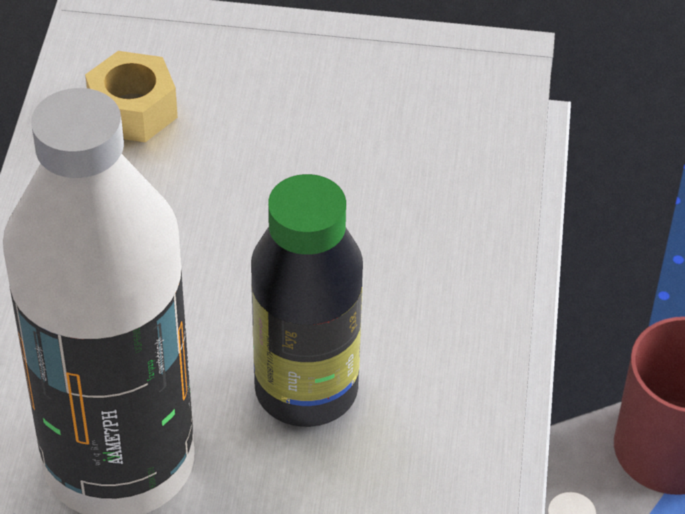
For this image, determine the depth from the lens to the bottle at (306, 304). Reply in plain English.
Relative to the camera, the bottle at (306, 304) sits at a depth of 74 cm.
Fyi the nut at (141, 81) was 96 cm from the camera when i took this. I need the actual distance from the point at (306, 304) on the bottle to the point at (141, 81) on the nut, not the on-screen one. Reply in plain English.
Measured in 3D, the distance from the point at (306, 304) on the bottle to the point at (141, 81) on the nut is 23.5 cm.
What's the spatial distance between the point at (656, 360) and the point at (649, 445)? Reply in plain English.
From the point at (656, 360) to the point at (649, 445) it is 8 cm.
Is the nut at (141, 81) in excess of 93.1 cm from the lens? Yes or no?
Yes.
